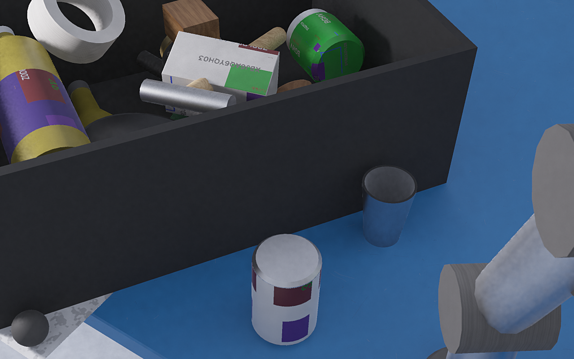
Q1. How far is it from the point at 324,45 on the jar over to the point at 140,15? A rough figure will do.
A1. Roughly 29 centimeters.

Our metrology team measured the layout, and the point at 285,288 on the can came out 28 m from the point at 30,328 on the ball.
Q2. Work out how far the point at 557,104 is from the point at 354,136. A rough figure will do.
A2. They're about 43 centimeters apart.

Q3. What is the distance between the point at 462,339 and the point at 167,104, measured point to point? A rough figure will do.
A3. Around 43 centimeters.

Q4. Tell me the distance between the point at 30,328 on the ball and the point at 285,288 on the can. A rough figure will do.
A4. It looks closer to 28 centimeters, so I'd double-check that 28 m.

